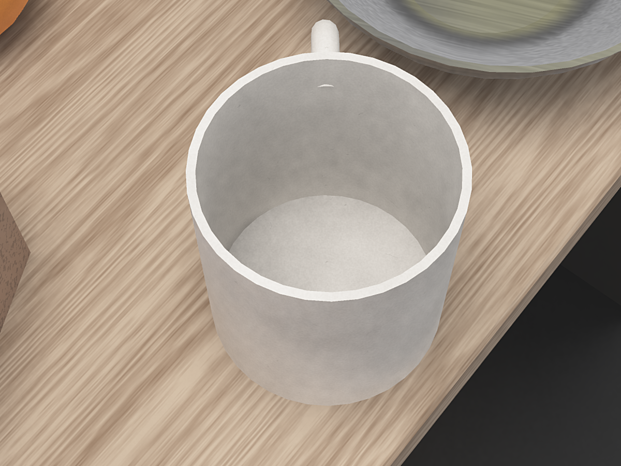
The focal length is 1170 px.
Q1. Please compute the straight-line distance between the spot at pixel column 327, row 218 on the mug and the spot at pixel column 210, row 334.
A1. around 6.7 cm

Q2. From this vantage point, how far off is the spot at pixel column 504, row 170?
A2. around 48.2 cm

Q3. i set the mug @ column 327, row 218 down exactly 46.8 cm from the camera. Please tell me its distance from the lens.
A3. 46.8 cm

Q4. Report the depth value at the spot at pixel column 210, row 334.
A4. around 45 cm

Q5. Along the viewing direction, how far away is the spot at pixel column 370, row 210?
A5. around 46.9 cm

